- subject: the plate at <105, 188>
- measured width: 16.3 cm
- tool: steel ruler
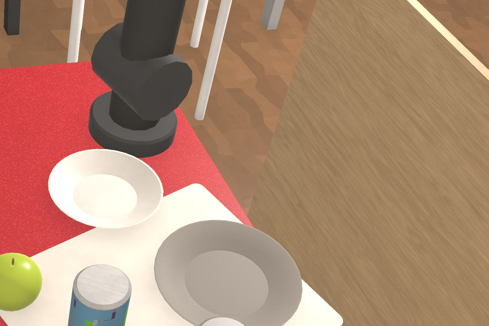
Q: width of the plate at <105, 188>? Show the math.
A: Actual size ≈ 16.3 cm (from the question)
So the width is 16.3 cm.
